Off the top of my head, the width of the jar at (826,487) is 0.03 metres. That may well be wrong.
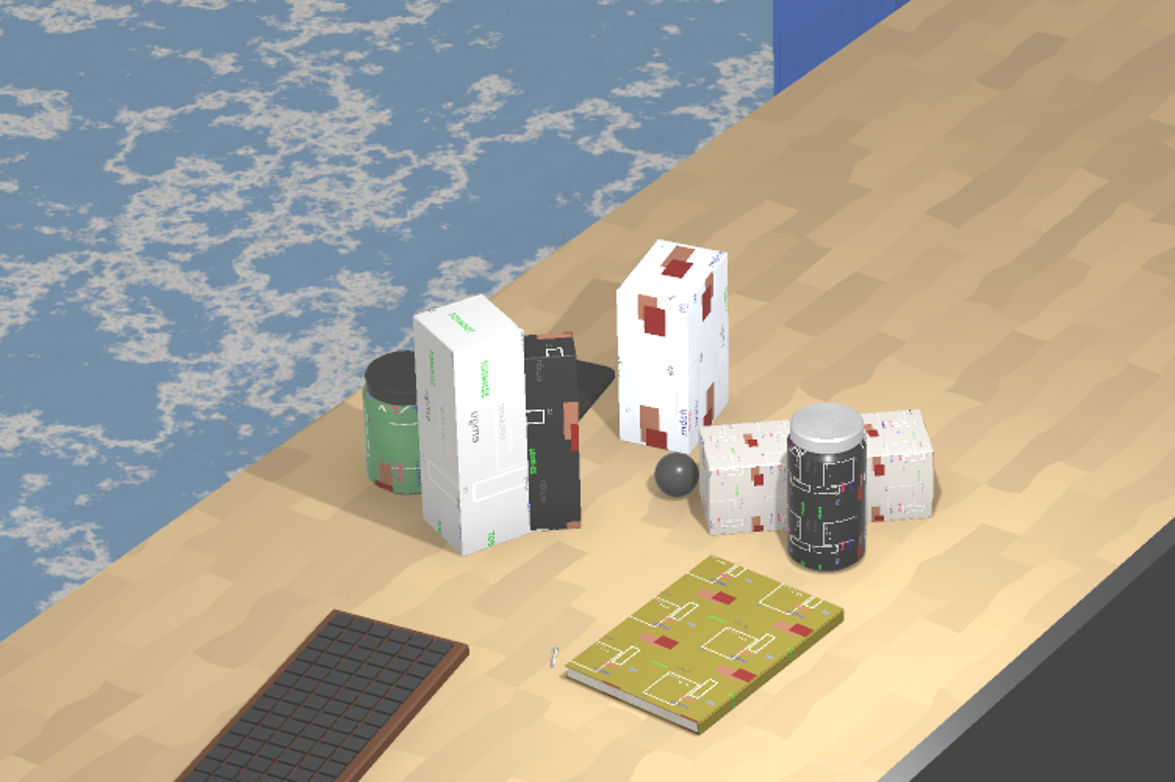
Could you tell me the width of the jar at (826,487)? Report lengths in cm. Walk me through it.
Depth ≈ 426.0 cm
Endpoints: (787, 487), (865, 487)
Size in the image = 865 - 787 = 78 px
Focal length ≈ 4980 px
Actual size = depth * size in the image / focal length = 426.0 * 78 / 4980 = 6.7 cm
